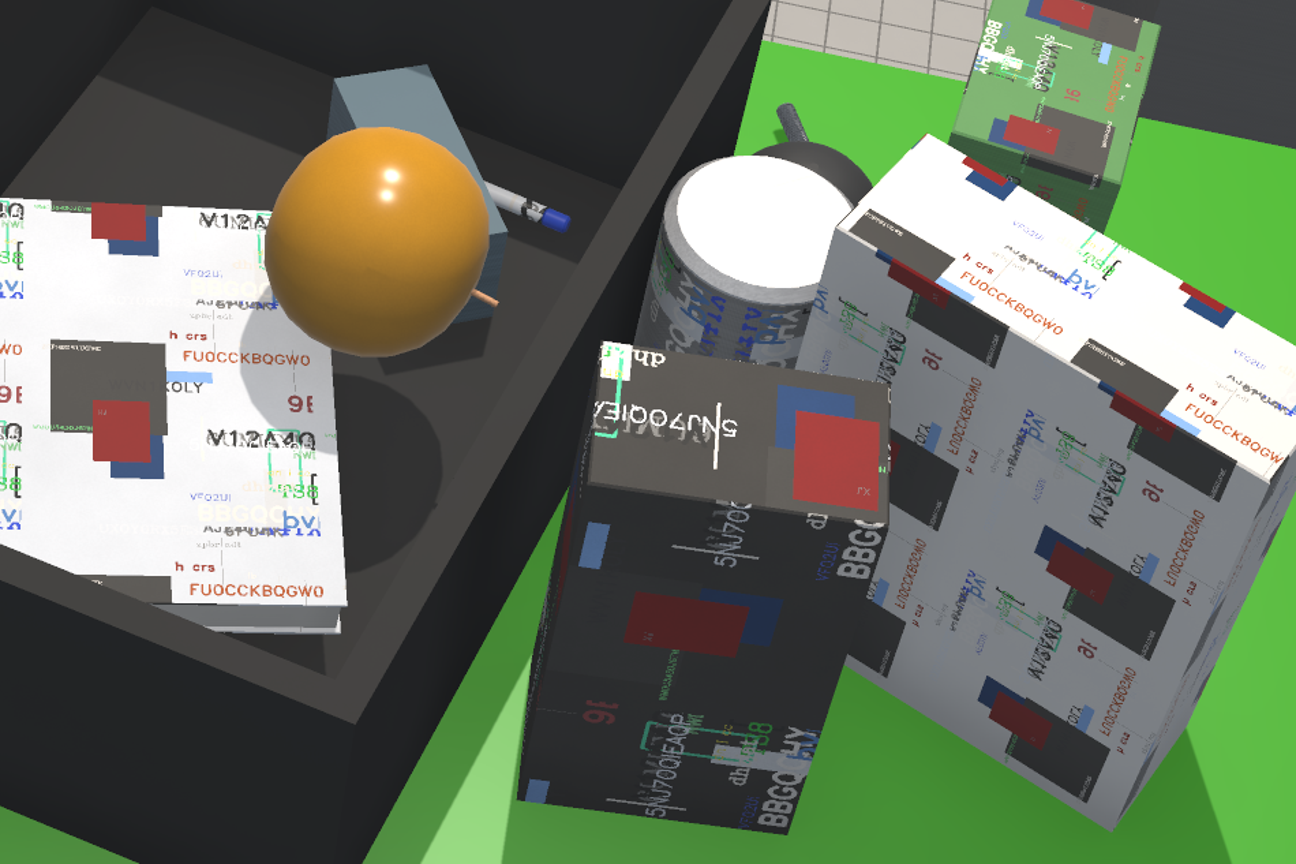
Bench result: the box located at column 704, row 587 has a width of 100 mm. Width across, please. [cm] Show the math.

Physical size = 10.0 cm (from the question)
There's nothing to calculate: the width is 10.0 cm.
